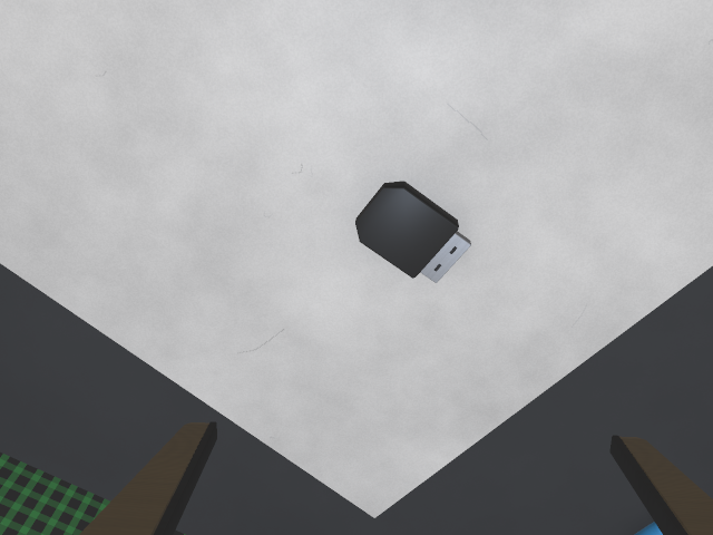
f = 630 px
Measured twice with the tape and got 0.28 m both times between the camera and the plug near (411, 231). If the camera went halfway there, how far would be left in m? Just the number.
0.14
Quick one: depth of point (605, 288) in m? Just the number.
0.298
